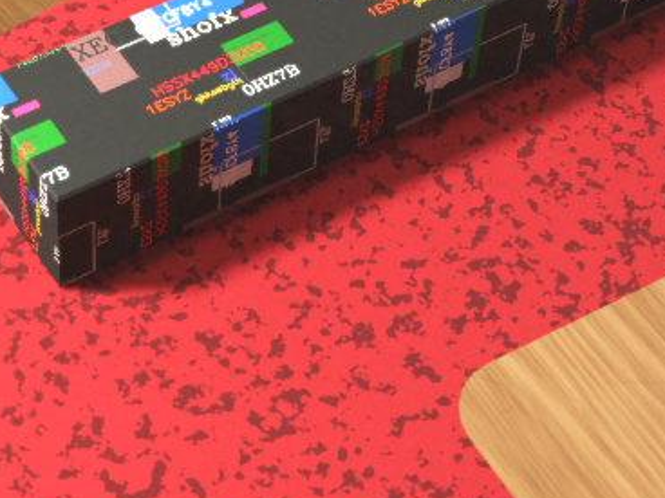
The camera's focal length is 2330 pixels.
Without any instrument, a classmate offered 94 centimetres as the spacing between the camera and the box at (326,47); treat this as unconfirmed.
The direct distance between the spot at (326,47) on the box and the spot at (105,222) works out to 7.2 centimetres.
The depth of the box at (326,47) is 58.5 centimetres.
